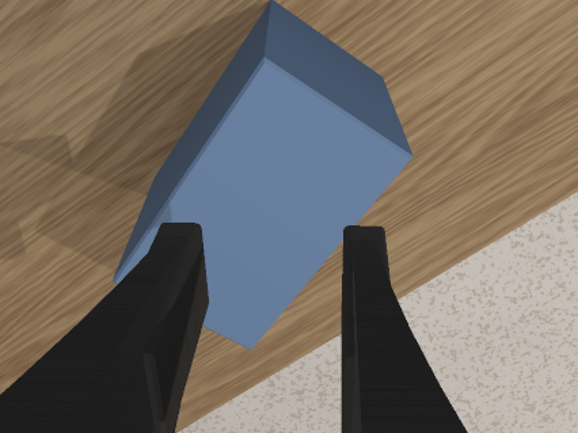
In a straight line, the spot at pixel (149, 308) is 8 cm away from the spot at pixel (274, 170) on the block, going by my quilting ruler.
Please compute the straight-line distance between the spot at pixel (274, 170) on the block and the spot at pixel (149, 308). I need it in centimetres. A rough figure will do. 8 cm
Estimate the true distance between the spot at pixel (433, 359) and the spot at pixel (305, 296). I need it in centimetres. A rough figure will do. about 6 cm
